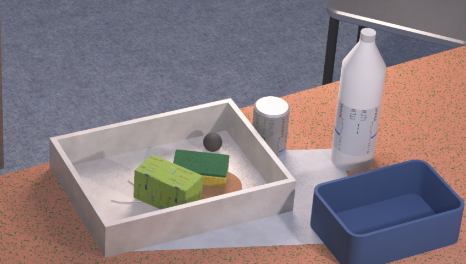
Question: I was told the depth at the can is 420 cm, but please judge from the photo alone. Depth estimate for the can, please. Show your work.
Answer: Real size: about 10.1 cm
Edges: (268, 145), (273, 96)
Size in the image = sqrt((273 - 268)^2 + (145 - 96)^2) = 49 px
Focal length: about 1670 px
Depth = focal length * real size / size in the image = 1670 * 10.1 / 49 = 344.2 cm
